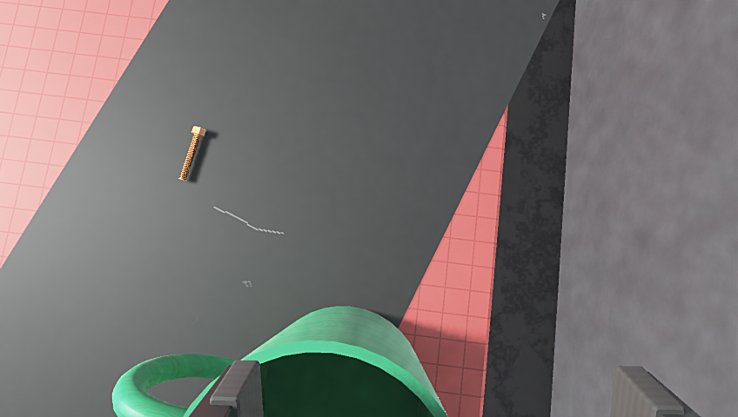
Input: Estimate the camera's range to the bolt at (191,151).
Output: About 9 inches.
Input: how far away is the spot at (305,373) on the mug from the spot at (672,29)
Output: The distance is about 29 inches.
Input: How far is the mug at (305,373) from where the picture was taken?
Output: Around 8.4 inches.
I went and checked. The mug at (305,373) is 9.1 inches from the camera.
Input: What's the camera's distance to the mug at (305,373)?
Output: 9.1 inches from the camera.
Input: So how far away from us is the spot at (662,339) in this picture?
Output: 24.7 inches.
